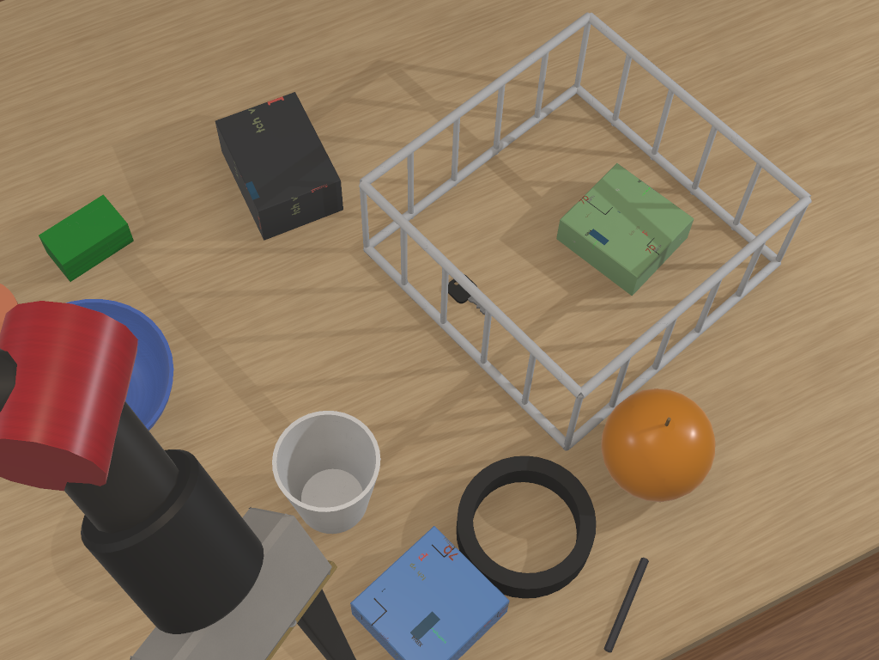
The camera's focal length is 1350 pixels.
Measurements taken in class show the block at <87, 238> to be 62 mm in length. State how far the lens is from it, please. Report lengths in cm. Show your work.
True size = 6.2 cm (as stated)
Opposite edges: (52, 259), (120, 216)
Size in the image = sqrt((120 - 52)^2 + (259 - 216)^2) = 80 px
Depth = focal length * true size / size in the image = 1350 * 6.2 / 80 = 104.6 cm
